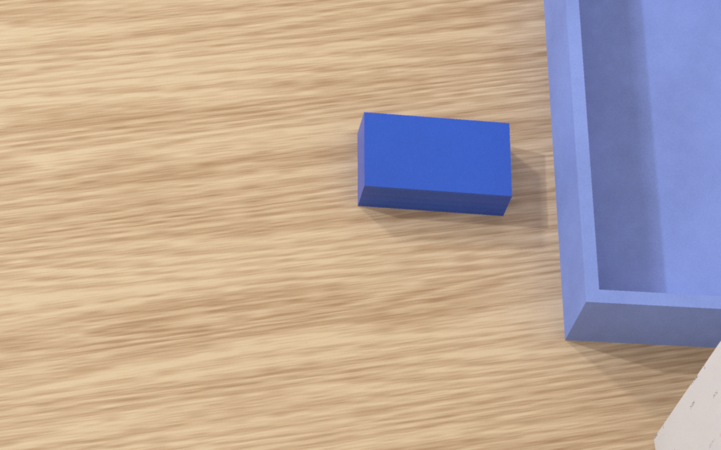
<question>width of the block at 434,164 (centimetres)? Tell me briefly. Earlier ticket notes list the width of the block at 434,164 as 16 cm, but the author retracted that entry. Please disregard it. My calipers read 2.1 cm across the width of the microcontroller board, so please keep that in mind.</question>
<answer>About 4.7 cm.</answer>
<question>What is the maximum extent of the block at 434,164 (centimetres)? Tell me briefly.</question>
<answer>Around 7.7 cm long.</answer>
